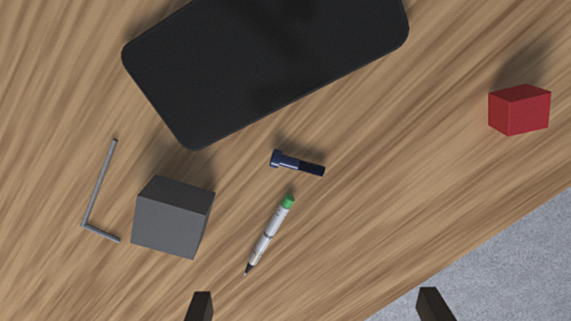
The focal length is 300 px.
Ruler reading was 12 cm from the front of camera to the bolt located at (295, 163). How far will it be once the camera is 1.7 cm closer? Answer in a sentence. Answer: Going by the figure you gave, it's 10.3 cm.
